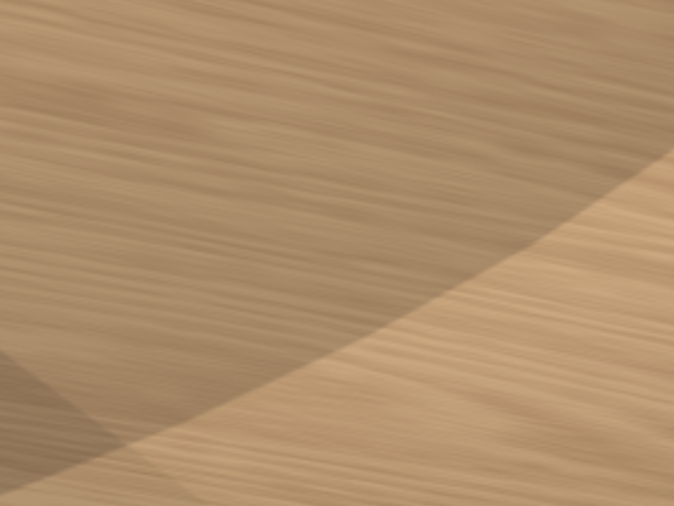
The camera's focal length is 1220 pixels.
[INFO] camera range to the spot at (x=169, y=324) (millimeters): 459
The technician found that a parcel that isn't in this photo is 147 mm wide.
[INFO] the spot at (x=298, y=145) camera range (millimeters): 397
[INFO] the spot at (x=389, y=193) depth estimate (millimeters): 411
